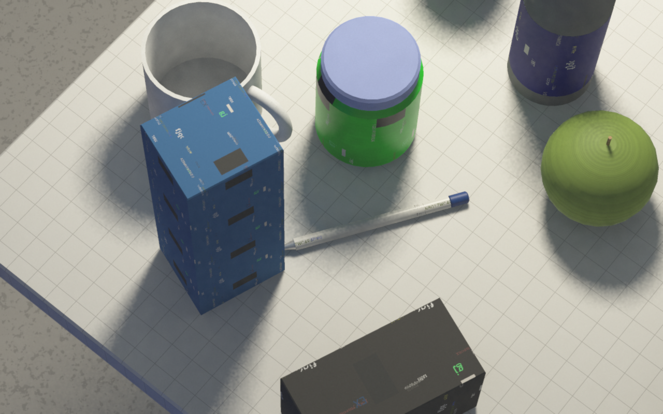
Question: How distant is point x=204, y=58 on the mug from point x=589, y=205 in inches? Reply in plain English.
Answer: Approximately 12.5 inches.

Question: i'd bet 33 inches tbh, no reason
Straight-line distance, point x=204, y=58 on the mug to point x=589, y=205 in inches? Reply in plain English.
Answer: Approximately 12.5 inches.

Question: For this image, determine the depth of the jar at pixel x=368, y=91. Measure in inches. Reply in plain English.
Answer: Maybe 50.5 inches.

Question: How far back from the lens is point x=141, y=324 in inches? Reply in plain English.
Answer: I'd estimate 51.8 inches.

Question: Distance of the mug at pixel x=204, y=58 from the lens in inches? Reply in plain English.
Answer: I'd estimate 55.3 inches.

